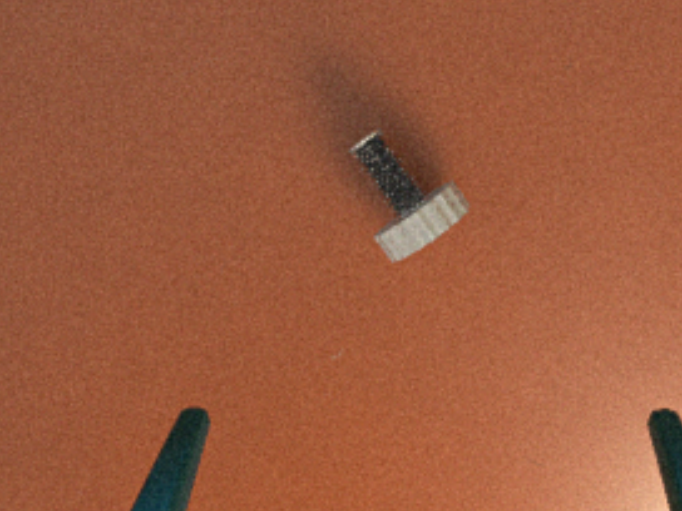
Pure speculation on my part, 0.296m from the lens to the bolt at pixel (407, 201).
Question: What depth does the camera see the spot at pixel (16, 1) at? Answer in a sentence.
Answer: The distance from the camera to the spot at pixel (16, 1) is 0.295m.

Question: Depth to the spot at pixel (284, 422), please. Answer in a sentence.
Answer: The depth of the spot at pixel (284, 422) is 0.317m.

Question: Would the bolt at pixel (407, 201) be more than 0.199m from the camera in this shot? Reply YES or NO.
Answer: YES

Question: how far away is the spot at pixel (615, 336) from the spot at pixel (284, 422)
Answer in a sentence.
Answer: Taking depth into account, the spot at pixel (284, 422) and the spot at pixel (615, 336) are 0.16m apart.

